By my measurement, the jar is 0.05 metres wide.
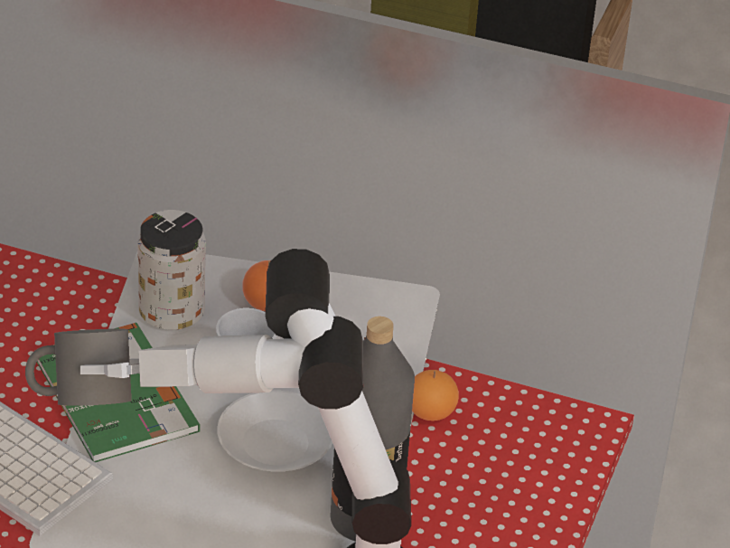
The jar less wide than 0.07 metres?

Yes.

